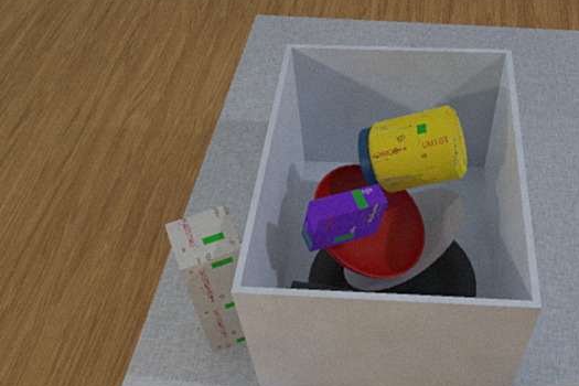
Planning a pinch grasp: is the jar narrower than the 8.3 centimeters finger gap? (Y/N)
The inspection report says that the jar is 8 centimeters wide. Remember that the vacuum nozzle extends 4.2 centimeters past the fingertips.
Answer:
Y
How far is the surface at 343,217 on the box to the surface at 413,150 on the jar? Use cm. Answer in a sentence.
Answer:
Between the surface at 343,217 on the box and the surface at 413,150 on the jar, the distance is 11.3 centimeters.
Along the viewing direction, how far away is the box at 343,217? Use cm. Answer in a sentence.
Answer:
The camera sees the box at 343,217 at a depth of 68 centimeters.
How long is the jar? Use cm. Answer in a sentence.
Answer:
The overall length of the jar works out to 12 centimeters.
